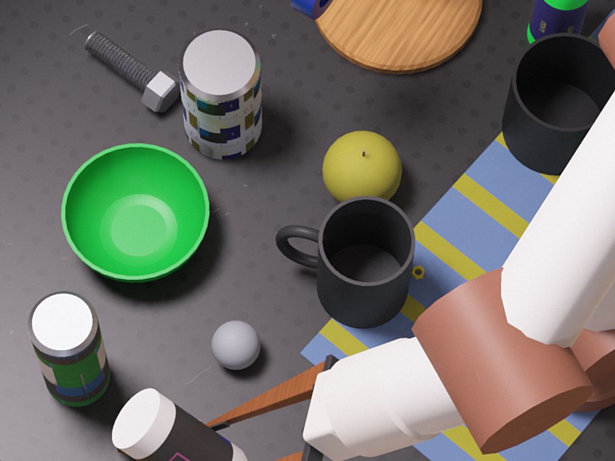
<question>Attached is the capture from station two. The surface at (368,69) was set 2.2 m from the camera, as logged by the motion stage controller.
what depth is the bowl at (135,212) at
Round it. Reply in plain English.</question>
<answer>The distance between the lens and the bowl at (135,212) is 2.1 m.</answer>
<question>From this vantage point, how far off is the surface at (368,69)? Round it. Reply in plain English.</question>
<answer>The surface at (368,69) sits 2.2 m from the camera.</answer>
